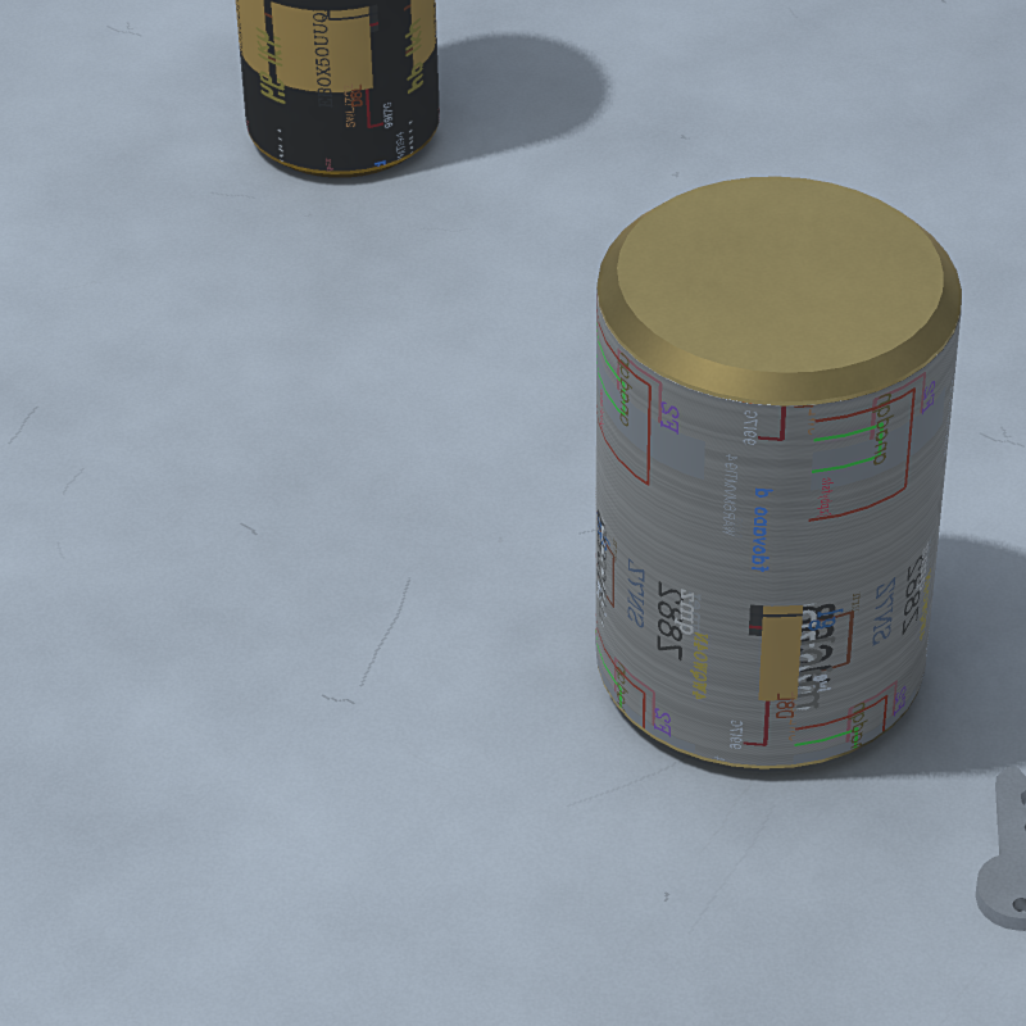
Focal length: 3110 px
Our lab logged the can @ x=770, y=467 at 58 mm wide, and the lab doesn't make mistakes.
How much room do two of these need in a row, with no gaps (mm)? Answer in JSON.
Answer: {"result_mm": 116}
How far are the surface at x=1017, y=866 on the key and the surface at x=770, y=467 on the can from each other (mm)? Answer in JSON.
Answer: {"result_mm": 85}
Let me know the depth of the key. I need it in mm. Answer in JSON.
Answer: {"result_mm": 524}
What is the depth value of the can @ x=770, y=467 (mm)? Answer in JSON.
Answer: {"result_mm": 495}
